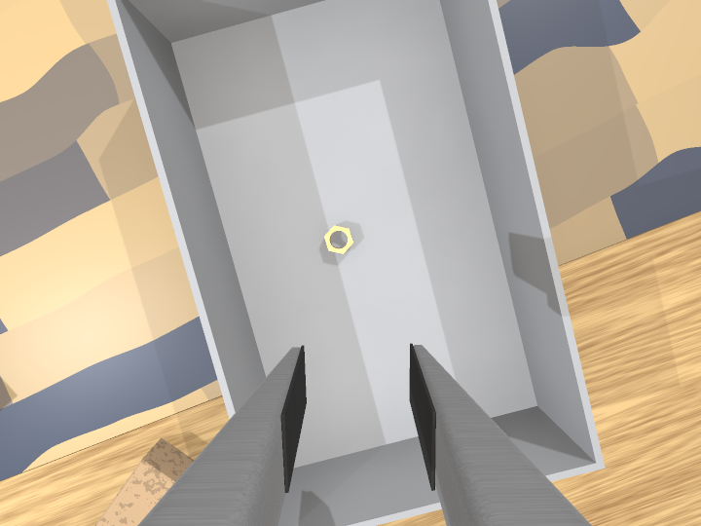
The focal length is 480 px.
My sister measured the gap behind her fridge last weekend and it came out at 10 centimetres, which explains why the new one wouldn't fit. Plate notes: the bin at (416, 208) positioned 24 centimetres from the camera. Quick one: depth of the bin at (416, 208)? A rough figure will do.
That's 24 centimetres.
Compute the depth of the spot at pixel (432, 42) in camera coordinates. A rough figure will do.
The depth is 23 centimetres.
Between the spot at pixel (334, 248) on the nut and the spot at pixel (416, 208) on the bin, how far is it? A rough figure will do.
I get 5 centimetres.
